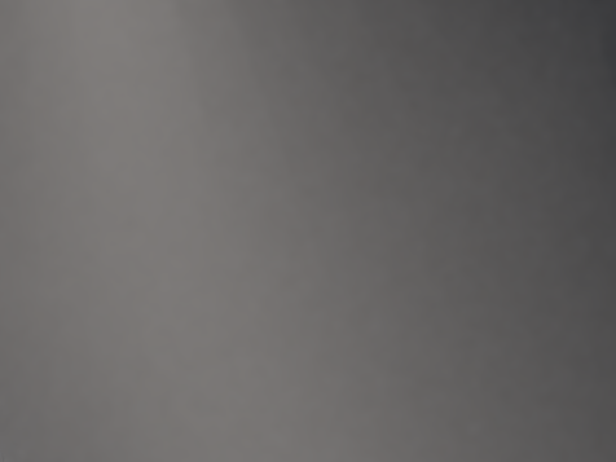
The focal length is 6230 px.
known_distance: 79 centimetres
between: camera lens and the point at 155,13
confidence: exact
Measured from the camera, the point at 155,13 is 79 centimetres away.
